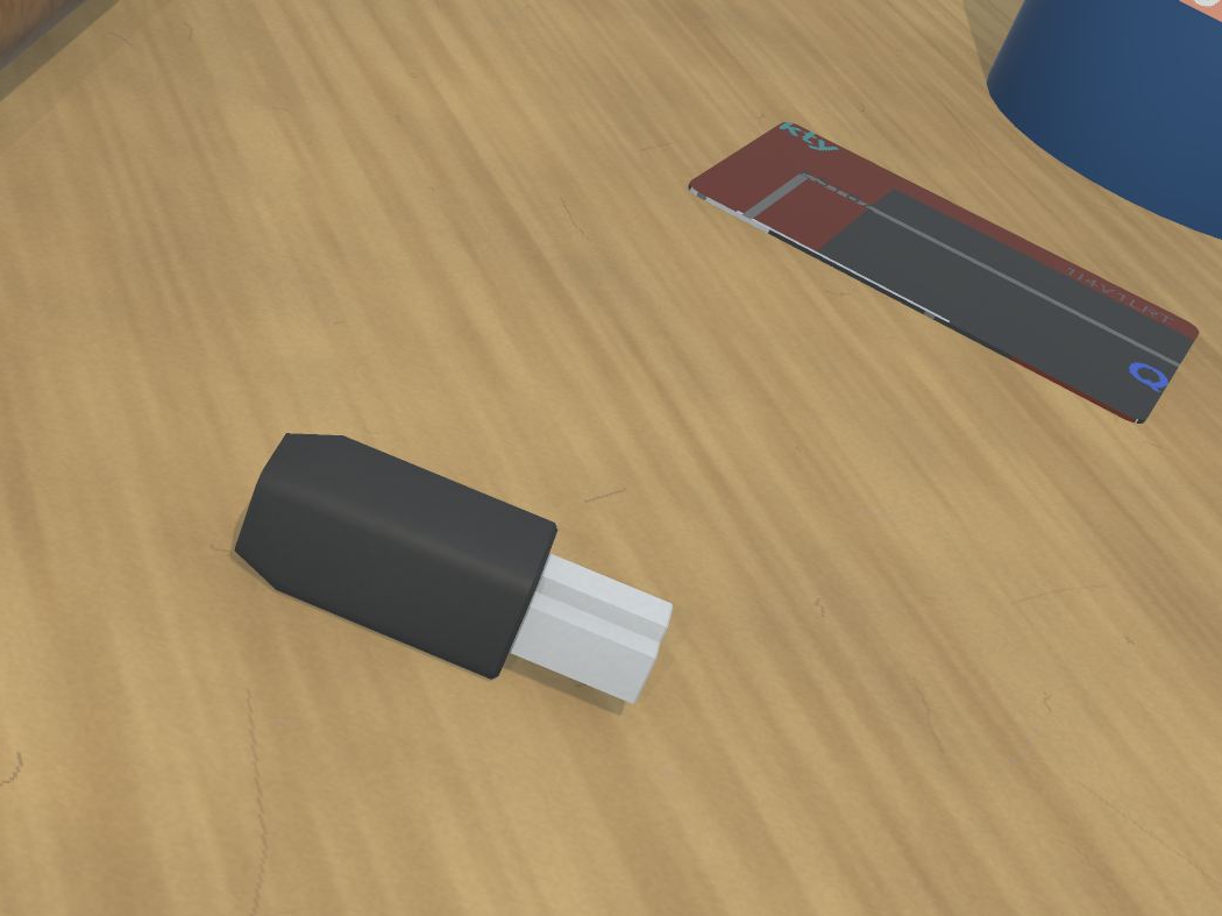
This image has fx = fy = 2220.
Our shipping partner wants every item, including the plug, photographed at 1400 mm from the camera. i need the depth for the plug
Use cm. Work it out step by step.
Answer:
Physical size ≈ 1.9 cm
Endpoints: (423, 651), (487, 495)
Size in the image = √((487 − 423)² + (651 − 495)²) = 169 px
Distance from the camera = focal length × physical size ÷ size in the image = 2220 × 1.9 ÷ 169 = 25.0 cm
